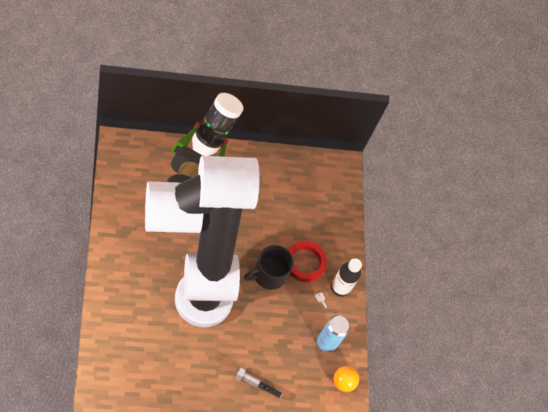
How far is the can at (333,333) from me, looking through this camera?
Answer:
8.3 ft.
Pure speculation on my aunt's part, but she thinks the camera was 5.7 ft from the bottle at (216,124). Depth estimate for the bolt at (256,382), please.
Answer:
8.4 ft.
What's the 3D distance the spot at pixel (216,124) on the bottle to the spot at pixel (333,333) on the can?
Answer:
1.8 ft.
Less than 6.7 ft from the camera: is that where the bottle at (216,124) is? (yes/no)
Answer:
No.
